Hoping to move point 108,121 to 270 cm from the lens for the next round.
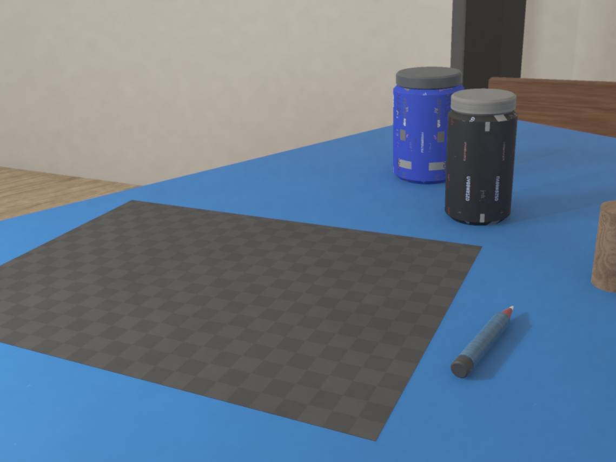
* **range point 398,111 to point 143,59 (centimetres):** 293
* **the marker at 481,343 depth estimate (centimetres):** 45
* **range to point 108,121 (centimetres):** 373
